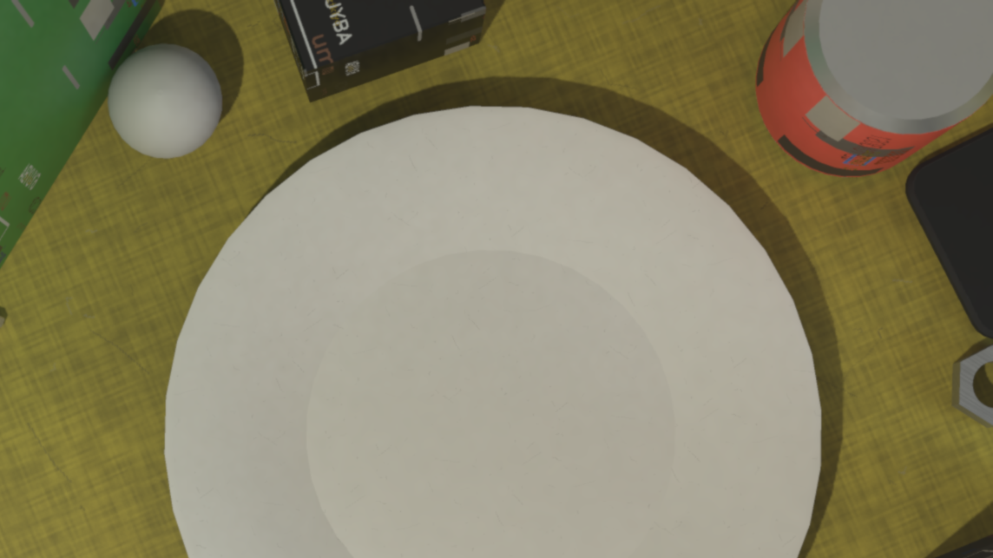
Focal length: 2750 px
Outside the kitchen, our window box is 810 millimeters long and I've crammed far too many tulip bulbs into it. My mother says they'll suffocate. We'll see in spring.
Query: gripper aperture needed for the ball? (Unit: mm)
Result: 39 millimeters.
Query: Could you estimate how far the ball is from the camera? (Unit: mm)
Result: 940 millimeters.
